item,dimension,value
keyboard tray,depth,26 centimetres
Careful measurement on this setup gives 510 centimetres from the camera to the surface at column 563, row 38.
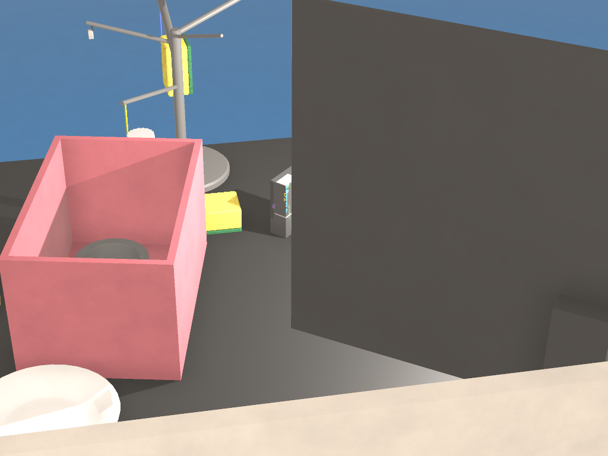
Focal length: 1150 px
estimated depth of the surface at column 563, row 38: 510 centimetres.
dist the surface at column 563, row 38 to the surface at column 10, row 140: 245 centimetres.
